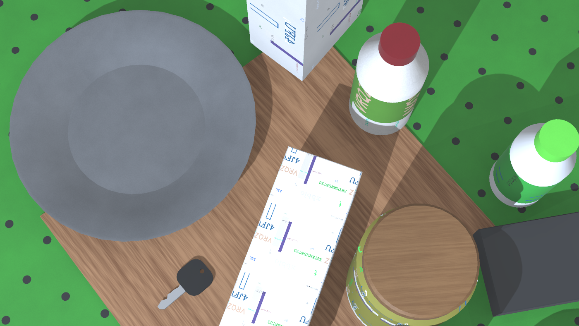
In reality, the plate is 0.21 metres wide.
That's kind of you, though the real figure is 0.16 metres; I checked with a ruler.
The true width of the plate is 0.16 metres.
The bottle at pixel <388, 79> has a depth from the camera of 0.47 metres.
